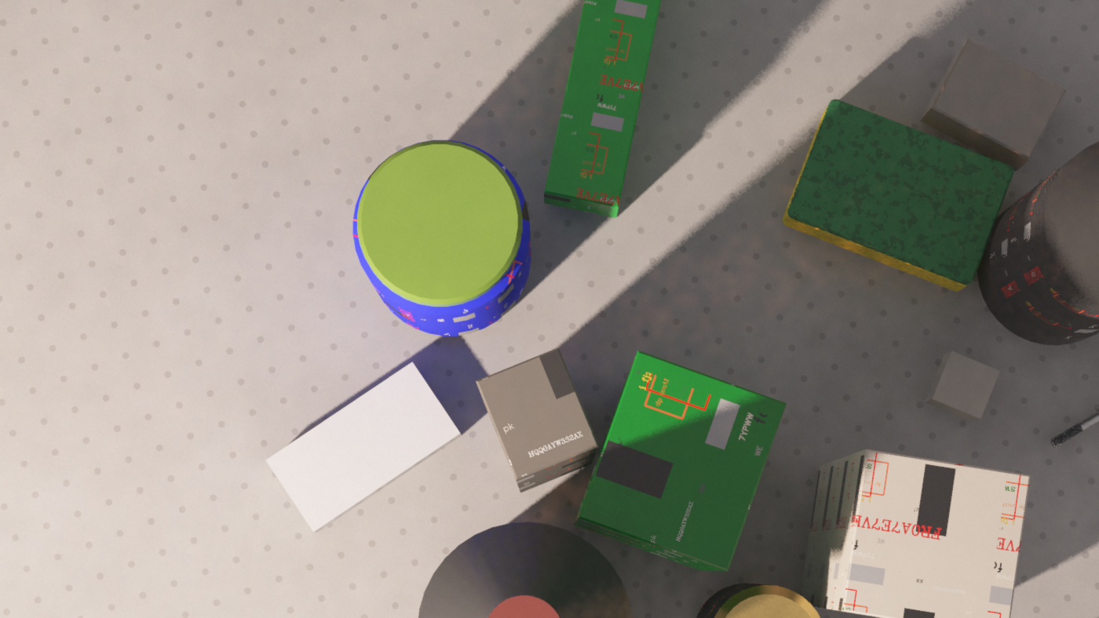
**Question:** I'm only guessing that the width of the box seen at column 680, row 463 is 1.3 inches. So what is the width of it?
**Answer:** 2.6 inches or so.

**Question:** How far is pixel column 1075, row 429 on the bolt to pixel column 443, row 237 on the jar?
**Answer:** I'd say 13.5 inches.

